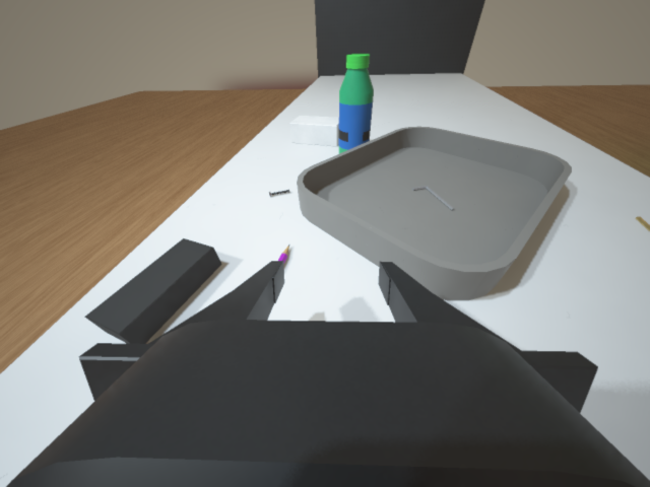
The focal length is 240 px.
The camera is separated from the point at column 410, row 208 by 26.9 cm.
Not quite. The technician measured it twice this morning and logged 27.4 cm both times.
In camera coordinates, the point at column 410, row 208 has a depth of 27.4 cm.
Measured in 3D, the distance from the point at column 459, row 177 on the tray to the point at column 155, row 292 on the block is 36.8 cm.
